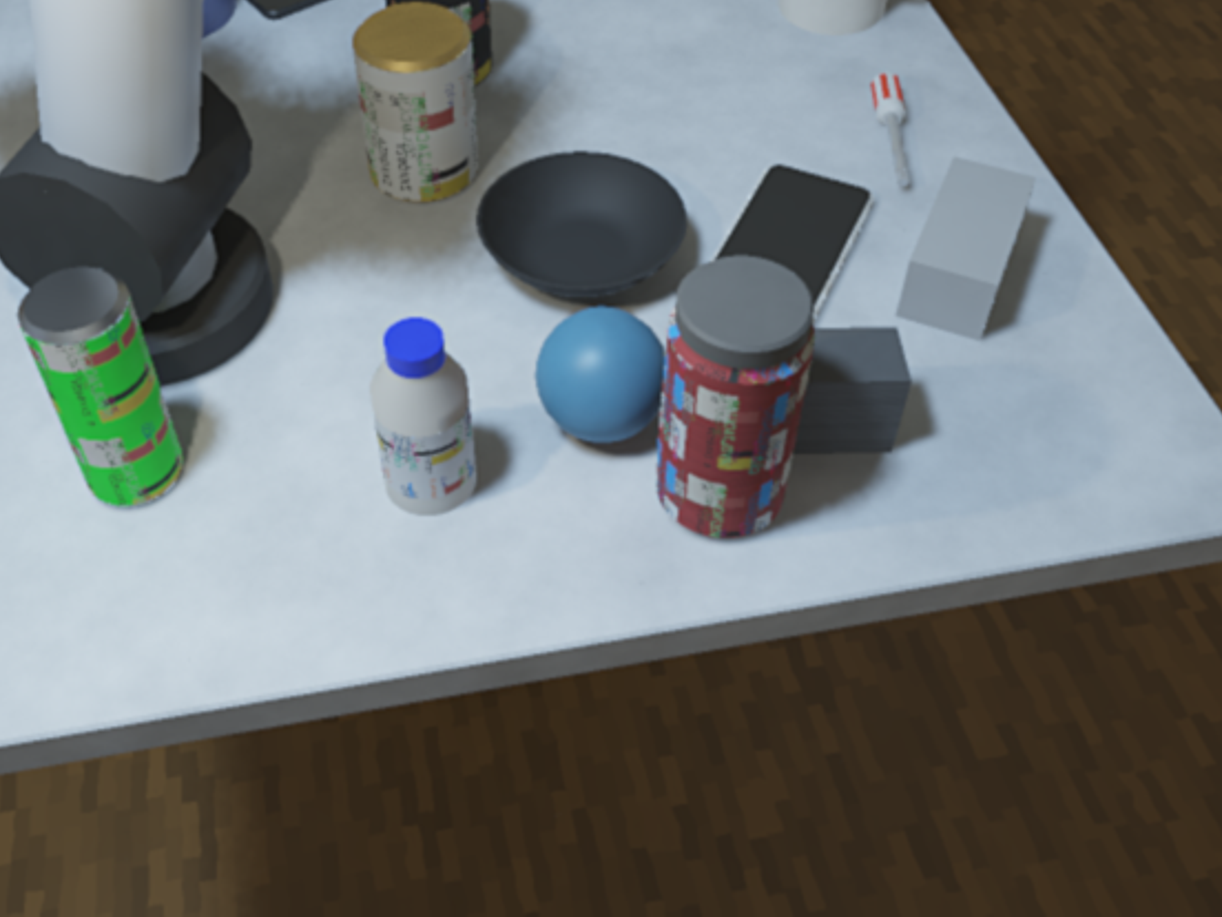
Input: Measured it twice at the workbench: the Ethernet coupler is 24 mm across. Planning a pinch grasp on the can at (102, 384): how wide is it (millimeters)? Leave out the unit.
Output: 51
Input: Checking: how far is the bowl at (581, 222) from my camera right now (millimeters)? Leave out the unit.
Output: 874
